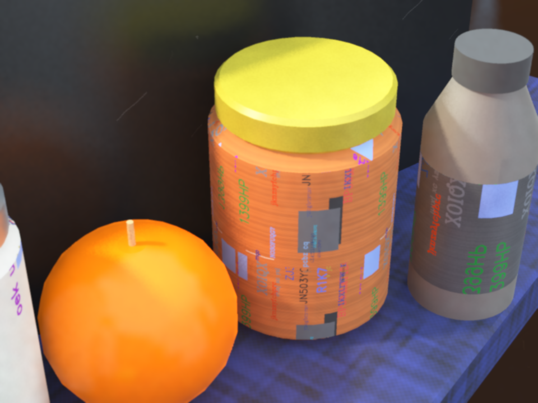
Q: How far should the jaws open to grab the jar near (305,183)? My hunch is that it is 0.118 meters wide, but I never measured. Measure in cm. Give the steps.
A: Depth ≈ 40.8 cm
Endpoints: (210, 188), (396, 188)
Size in pixels = 396 − 210 = 186 px
Focal length ≈ 1010 px
Actual size = depth × size in pixels ÷ focal length = 40.8 × 186 ÷ 1010 = 7.5 cm
